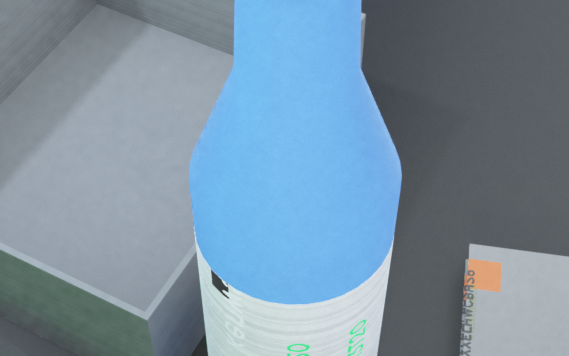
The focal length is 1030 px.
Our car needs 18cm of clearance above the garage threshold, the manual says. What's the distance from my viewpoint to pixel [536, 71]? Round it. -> 51cm
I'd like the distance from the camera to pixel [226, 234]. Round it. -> 27cm
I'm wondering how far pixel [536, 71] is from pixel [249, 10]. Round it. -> 31cm
